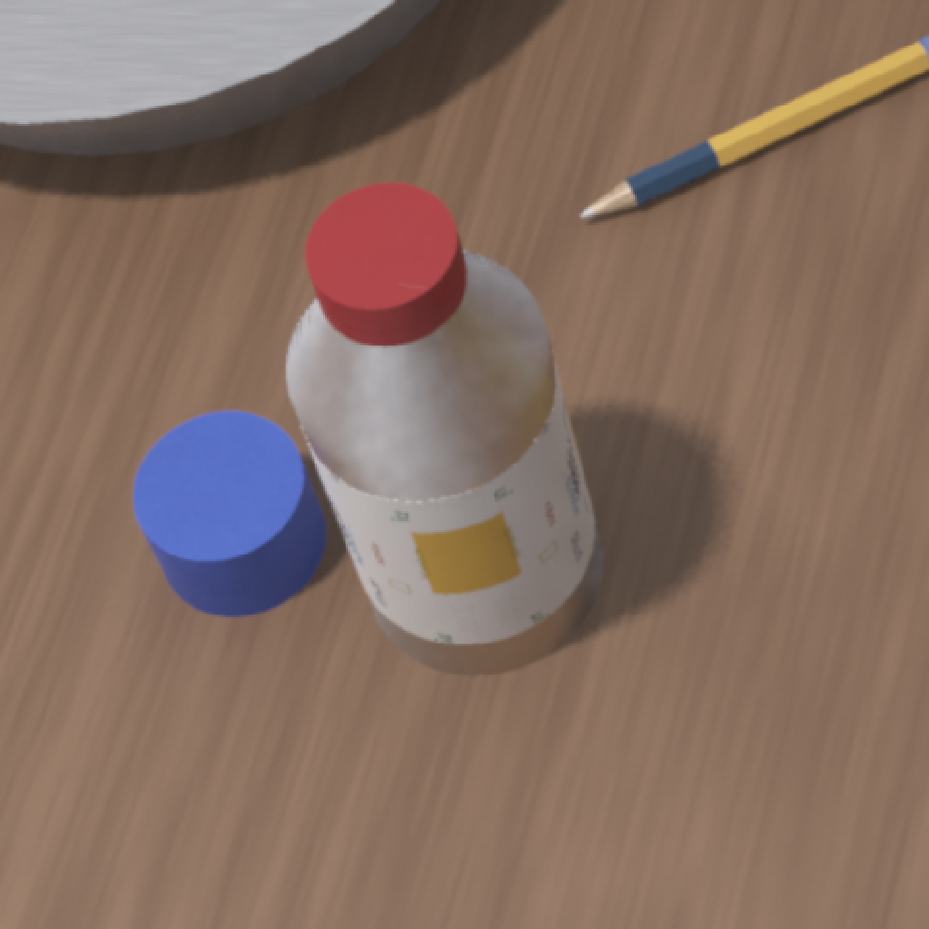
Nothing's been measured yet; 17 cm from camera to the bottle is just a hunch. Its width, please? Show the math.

Distance from the camera ≈ 65.2 cm
Edge pixels: (320, 472), (559, 382)
Size in the image = √((559 − 320)² + (472 − 382)²) = 255 px
Focal length ≈ 3190 px
True size = distance from the camera × size in the image ÷ focal length = 65.2 × 255 ÷ 3190 = 5.2 cm
